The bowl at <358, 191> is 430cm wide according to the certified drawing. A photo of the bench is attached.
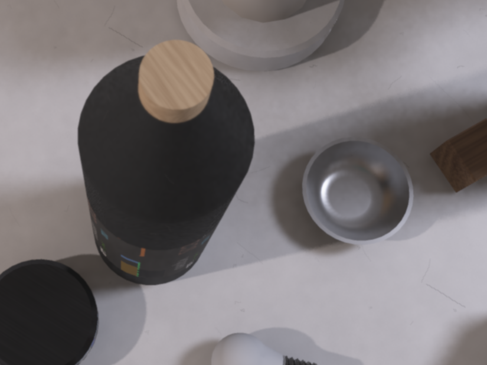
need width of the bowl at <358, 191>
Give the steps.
430cm can't be right, so I'll go by the picture.
Distance from the camera ≈ 60.8 cm
Edge pixels: (302, 190), (412, 190)
Size in the image = 412 − 302 = 110 px
Focal length ≈ 800 px
True size = distance from the camera × size in the image / focal length = 60.8 × 110 / 800 = 8.4 cm
